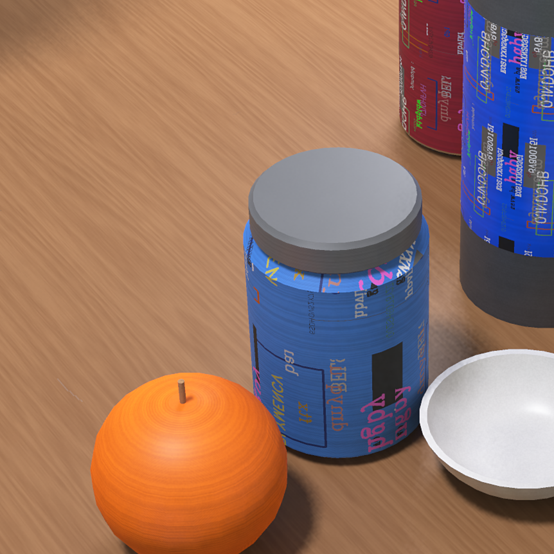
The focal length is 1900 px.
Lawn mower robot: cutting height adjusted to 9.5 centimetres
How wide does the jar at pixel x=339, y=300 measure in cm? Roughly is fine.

around 7 centimetres

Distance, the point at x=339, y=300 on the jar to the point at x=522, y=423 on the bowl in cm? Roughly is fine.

around 11 centimetres

